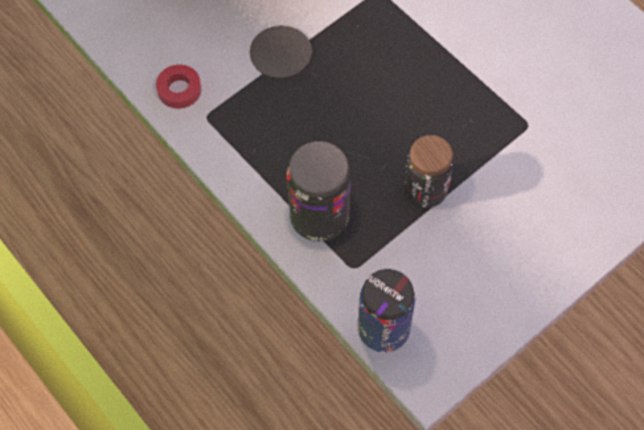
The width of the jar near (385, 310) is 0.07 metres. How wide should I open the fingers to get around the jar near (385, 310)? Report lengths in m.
0.07 metres.
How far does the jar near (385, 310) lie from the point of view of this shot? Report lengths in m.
About 1.49 metres.
